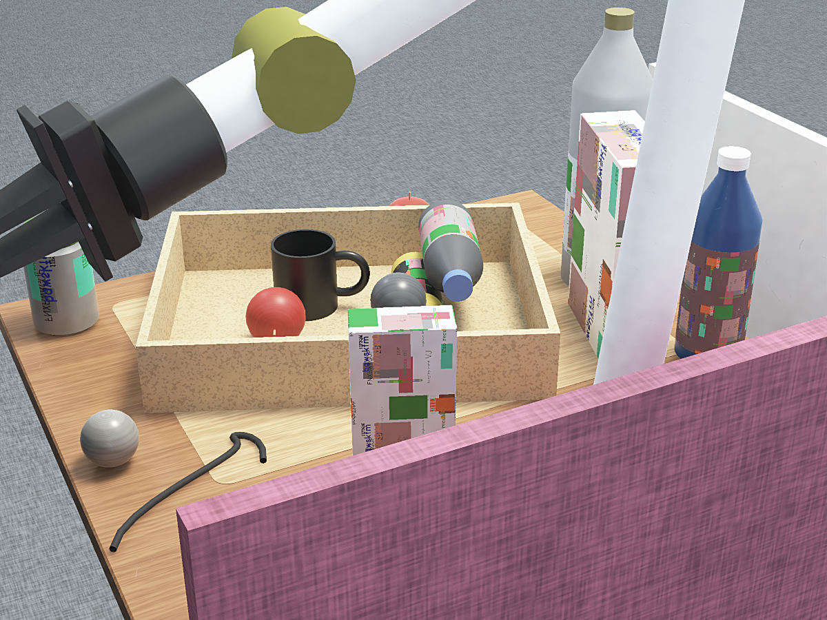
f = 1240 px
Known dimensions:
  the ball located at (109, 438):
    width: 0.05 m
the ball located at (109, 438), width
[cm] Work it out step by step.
Real span ≈ 5.0 cm (as stated)
Answer: 5.0 cm
